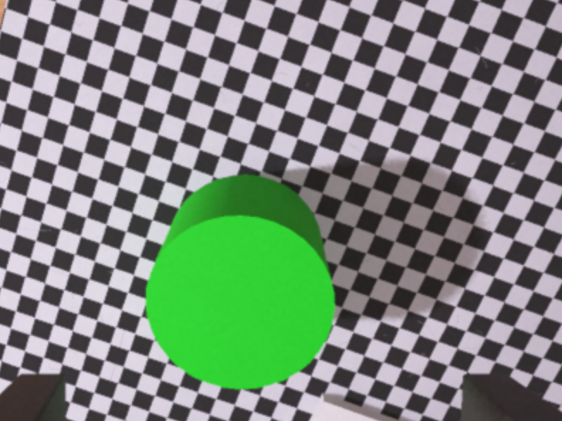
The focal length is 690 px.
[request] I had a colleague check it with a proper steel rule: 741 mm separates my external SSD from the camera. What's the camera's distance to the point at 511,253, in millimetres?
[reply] 283 mm
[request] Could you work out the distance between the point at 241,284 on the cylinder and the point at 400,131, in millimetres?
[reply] 90 mm
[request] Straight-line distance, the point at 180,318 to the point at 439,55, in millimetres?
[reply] 133 mm
